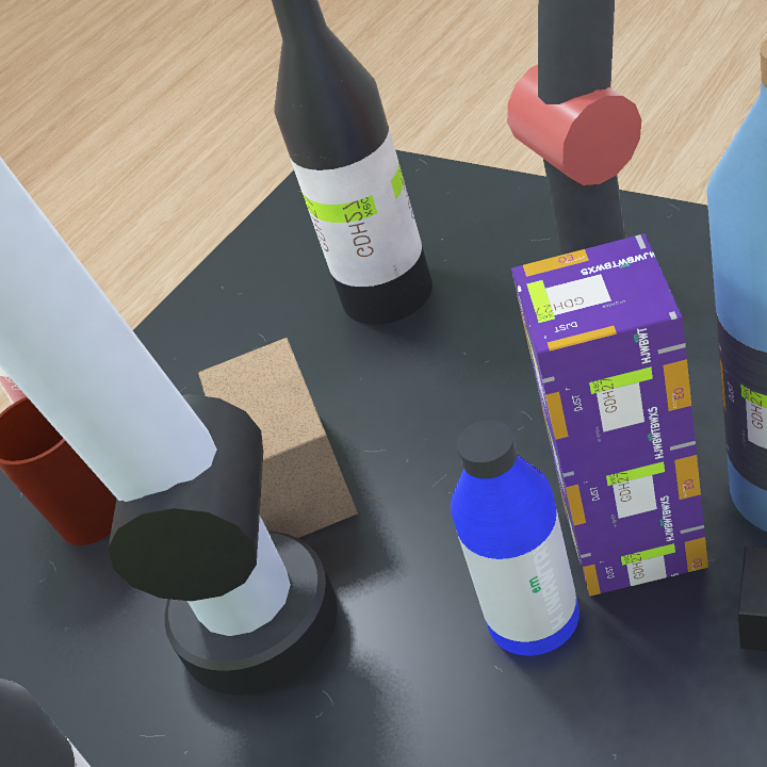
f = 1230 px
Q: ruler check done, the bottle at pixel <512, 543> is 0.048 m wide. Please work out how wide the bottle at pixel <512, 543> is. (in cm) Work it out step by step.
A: Actual span = 4.8 cm (as stated)
No estimate is needed, so the answer is 4.8 cm.
